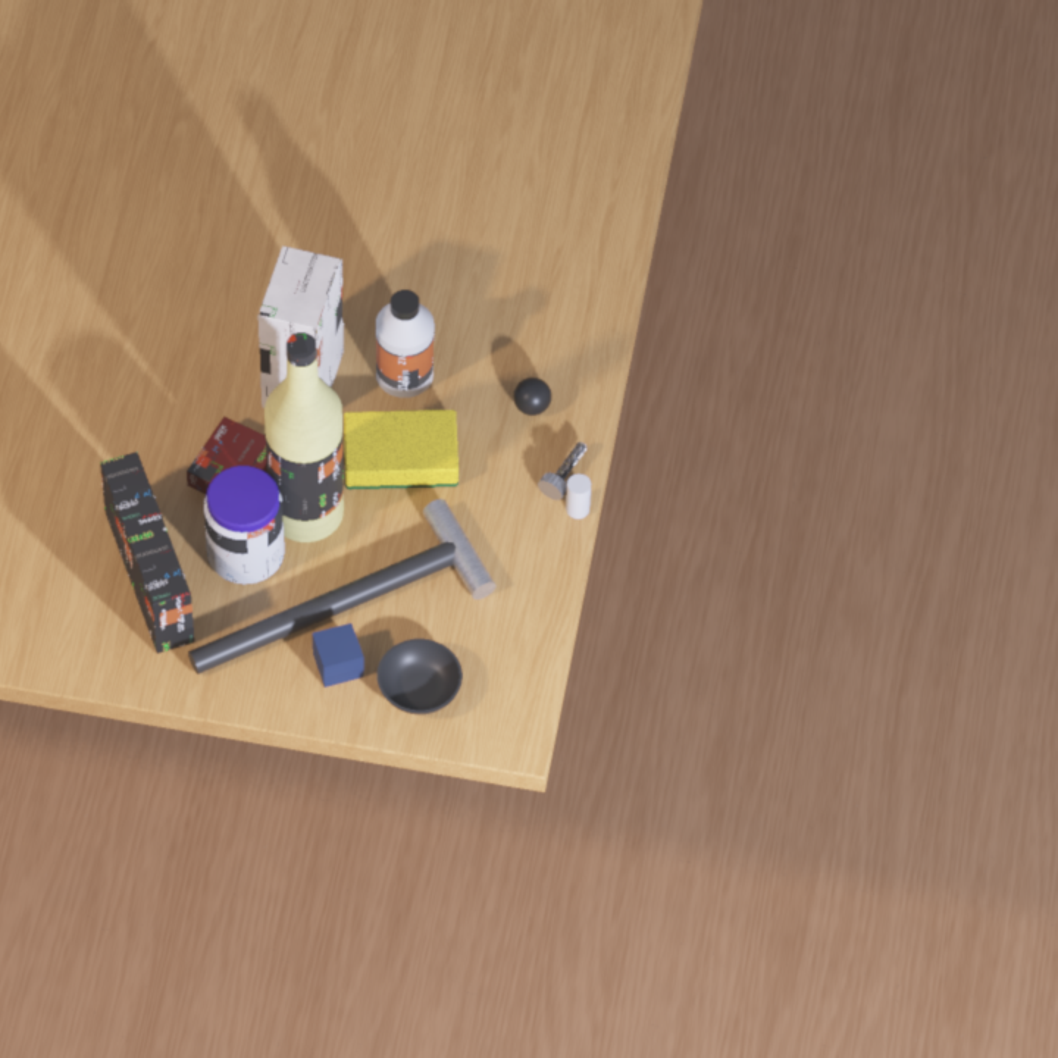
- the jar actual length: 0.12 m.
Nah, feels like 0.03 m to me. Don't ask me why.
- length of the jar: 0.12 m.
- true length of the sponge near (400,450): 0.11 m.
